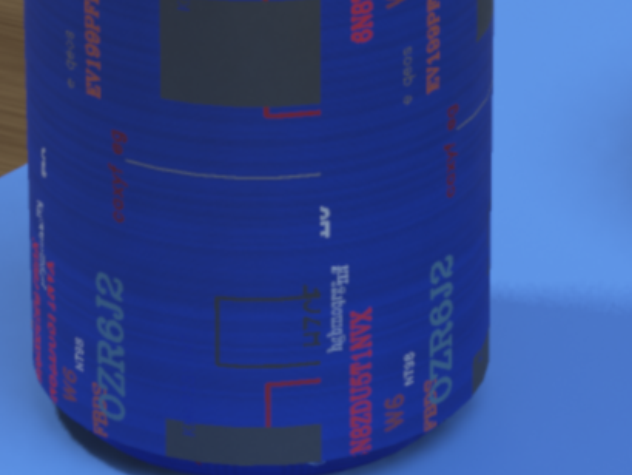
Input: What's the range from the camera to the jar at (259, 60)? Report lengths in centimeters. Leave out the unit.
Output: 87.2
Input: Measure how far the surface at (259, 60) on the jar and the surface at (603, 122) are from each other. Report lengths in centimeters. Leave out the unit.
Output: 15.4
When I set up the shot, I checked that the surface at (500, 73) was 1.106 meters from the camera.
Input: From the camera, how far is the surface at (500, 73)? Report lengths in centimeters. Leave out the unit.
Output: 110.6
